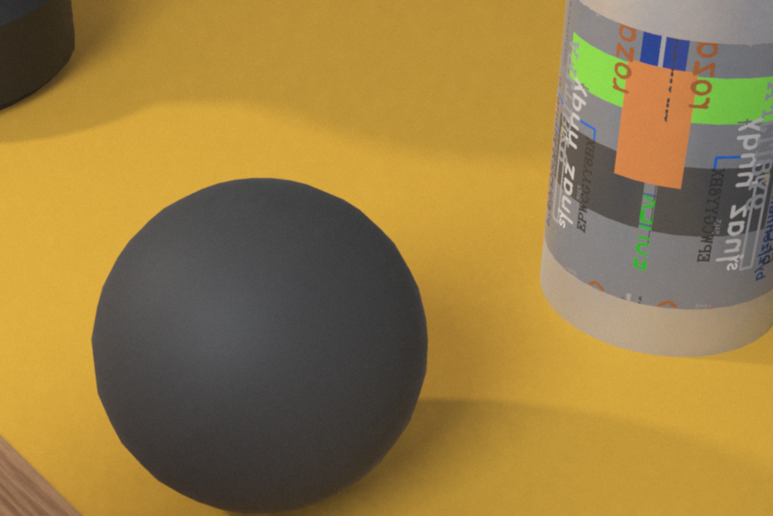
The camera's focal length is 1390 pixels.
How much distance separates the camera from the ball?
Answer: around 10.4 inches
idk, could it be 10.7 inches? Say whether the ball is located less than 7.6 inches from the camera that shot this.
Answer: no
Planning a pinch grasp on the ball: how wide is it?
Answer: around 2.7 inches
